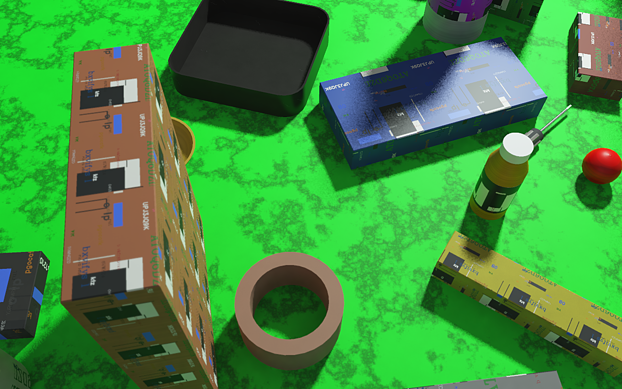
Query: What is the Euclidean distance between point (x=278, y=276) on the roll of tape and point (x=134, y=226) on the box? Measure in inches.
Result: 10.4 inches
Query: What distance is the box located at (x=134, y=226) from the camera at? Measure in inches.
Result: 13.4 inches
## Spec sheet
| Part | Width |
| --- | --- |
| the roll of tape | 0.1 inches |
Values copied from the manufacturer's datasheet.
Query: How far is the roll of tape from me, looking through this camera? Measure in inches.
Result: 23 inches
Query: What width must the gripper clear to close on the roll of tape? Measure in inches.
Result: It looks closer to 4.1 inches, so I'd double-check that 0.1 inches.
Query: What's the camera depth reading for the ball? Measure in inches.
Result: 25.6 inches
